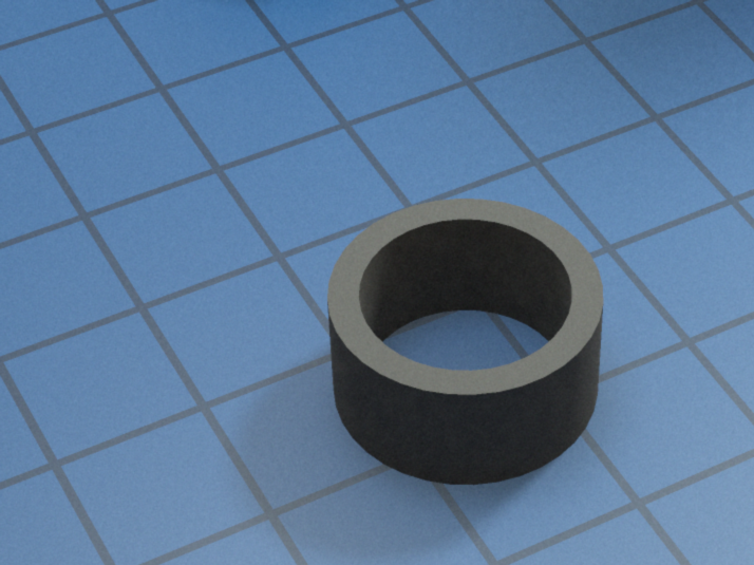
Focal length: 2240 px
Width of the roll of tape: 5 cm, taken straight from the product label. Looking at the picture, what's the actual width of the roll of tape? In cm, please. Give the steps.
Physical size = 5.0 cm (from the question)
No estimate is needed, so the answer is 5.0 cm.
